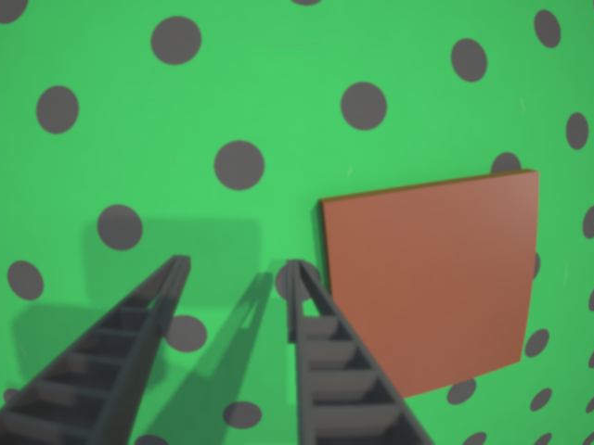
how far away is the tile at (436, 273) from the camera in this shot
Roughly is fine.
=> about 0.14 meters
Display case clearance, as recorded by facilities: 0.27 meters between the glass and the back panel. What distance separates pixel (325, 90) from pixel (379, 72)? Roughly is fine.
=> about 0.02 meters
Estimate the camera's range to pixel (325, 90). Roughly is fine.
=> about 0.12 meters
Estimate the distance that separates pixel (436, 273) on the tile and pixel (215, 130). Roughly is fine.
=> about 0.09 meters
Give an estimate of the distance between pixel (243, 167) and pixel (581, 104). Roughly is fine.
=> about 0.14 meters
